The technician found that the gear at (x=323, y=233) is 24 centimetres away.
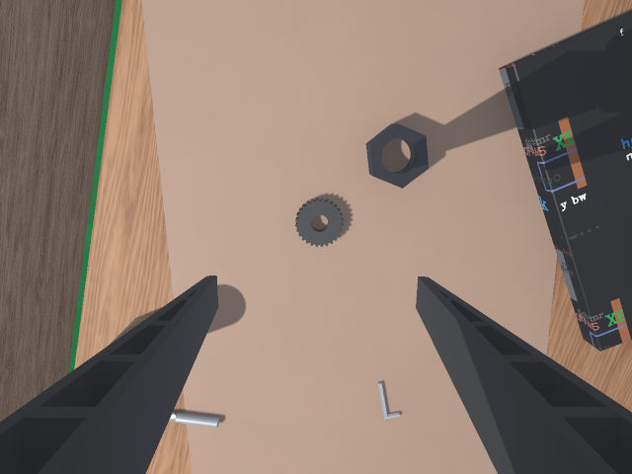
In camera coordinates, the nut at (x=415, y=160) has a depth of 22.6 centimetres.
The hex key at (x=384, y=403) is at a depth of 27 centimetres.
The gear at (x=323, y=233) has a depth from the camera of 24 centimetres.
